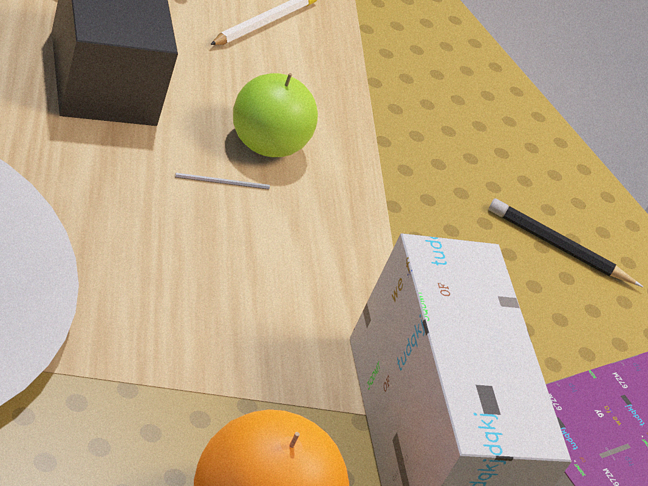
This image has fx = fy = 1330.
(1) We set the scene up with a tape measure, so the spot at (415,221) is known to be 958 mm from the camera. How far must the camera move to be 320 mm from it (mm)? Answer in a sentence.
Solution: Going by the figure you gave, it's 638 mm.
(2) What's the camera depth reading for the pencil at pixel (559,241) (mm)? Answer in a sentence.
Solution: The distance between the lens and the pencil at pixel (559,241) is 980 mm.
